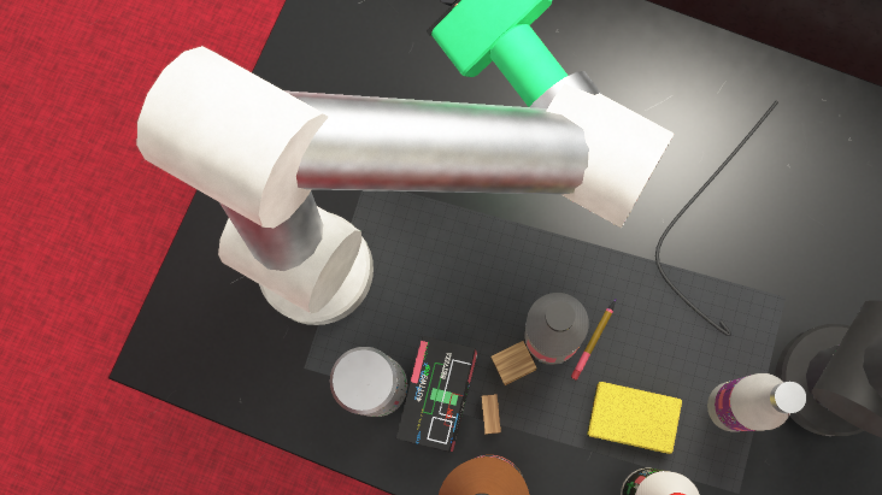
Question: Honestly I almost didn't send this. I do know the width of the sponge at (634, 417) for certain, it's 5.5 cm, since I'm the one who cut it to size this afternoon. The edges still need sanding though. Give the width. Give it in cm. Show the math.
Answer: Actual size ≈ 5.5 cm, as given
So the width is 5.5 cm.
